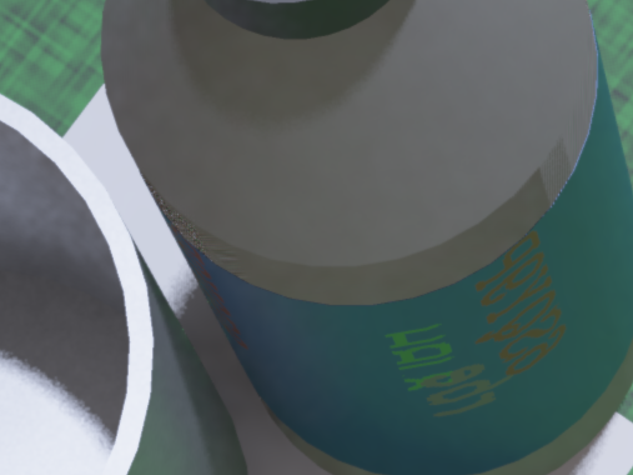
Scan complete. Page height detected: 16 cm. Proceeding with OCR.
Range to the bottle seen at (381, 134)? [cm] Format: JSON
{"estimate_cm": 64.4}
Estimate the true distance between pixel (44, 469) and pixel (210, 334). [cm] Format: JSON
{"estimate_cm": 3.2}
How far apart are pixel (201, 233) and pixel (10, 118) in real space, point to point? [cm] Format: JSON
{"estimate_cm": 4.7}
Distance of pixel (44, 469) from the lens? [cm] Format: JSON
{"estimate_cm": 78.2}
